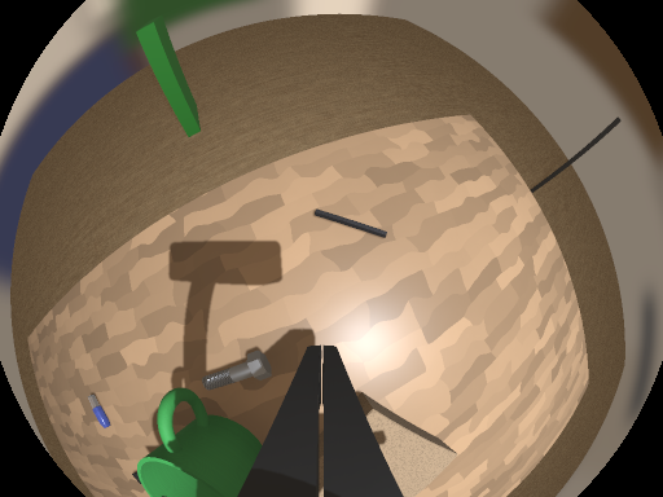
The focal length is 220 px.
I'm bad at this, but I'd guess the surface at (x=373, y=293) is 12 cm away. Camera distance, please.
16.5 cm.
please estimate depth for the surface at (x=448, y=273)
17.5 cm.
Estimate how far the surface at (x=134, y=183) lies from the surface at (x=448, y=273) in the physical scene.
183.5 cm.
